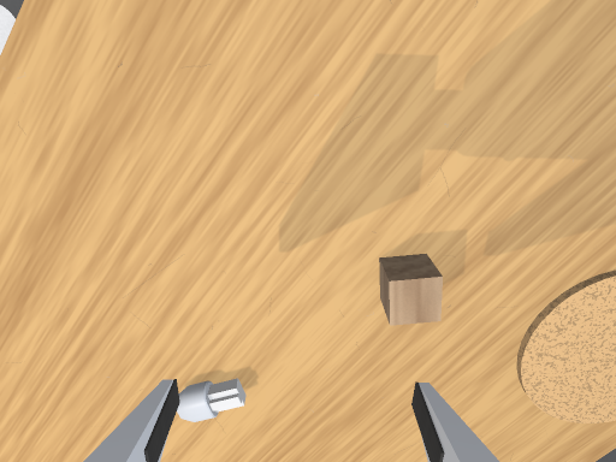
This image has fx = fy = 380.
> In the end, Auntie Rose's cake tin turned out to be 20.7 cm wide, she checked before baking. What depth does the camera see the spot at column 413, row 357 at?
18.8 cm
